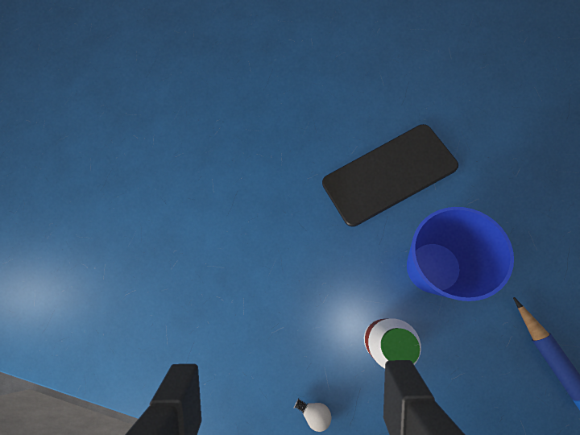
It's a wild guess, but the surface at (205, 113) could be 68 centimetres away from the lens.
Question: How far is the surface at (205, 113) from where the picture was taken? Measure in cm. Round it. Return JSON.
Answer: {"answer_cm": 50}

